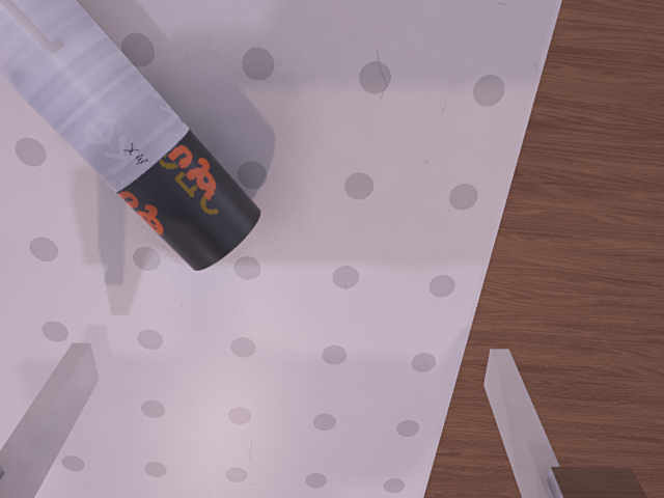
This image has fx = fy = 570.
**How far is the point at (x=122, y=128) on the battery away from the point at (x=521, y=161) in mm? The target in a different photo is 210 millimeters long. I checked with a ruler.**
~1037 millimeters

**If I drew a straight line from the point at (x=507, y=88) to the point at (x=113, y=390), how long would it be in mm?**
~136 millimeters

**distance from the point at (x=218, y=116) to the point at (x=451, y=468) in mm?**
~1471 millimeters

